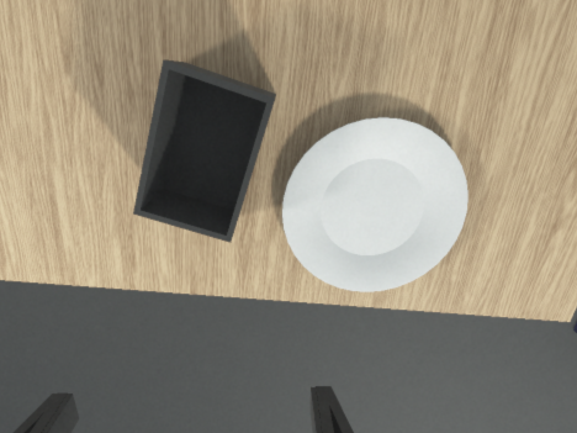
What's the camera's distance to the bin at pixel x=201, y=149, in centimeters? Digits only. 41.7
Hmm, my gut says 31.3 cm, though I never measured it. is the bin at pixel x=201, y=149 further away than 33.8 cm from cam Yes.
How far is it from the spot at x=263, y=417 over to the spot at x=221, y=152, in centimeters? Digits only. 129.6
